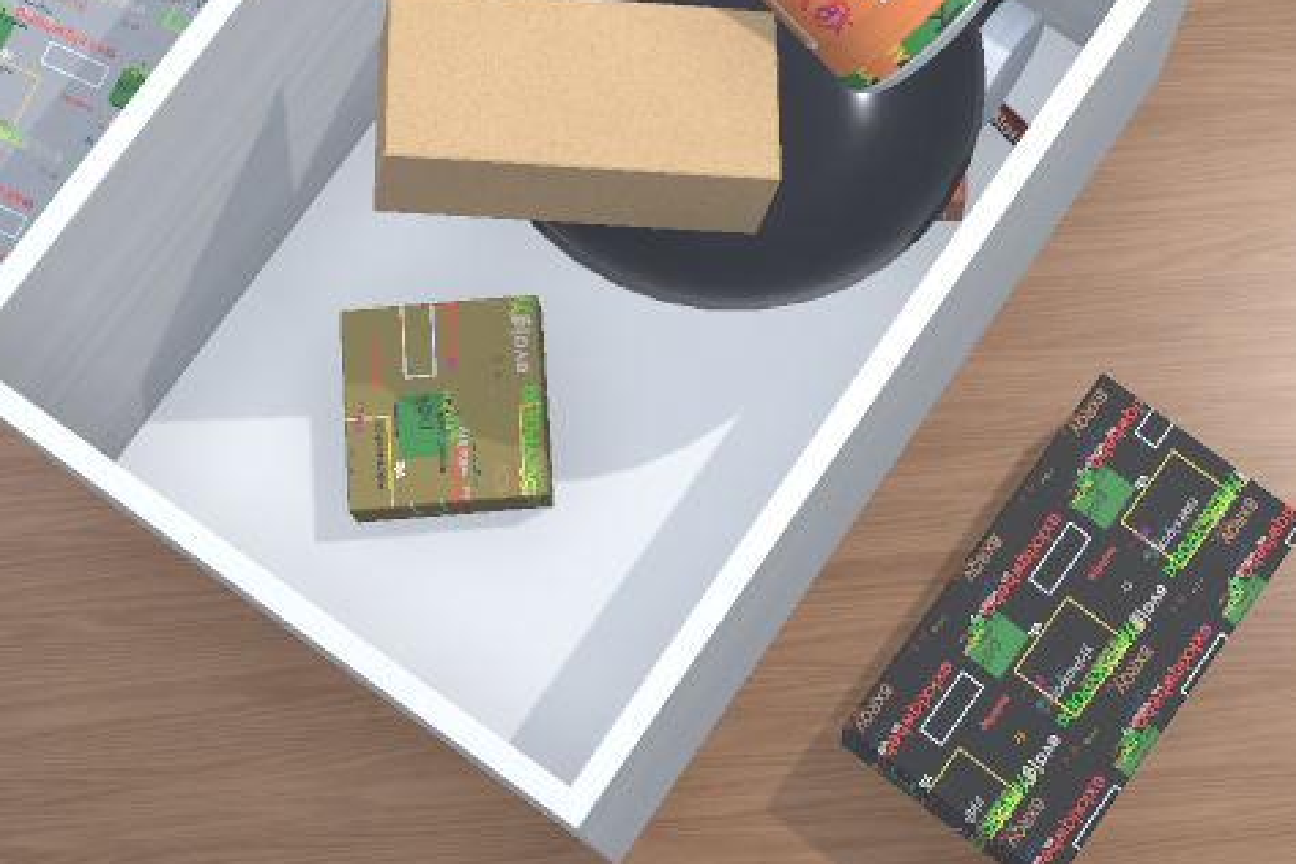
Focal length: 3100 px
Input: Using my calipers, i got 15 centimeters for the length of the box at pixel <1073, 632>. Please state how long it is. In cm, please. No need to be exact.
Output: The stated value is 15 centimeters.
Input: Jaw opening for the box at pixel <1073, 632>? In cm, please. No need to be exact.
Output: 8 centimeters wide.
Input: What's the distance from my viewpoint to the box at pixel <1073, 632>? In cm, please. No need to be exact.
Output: Depth: 102 centimeters.
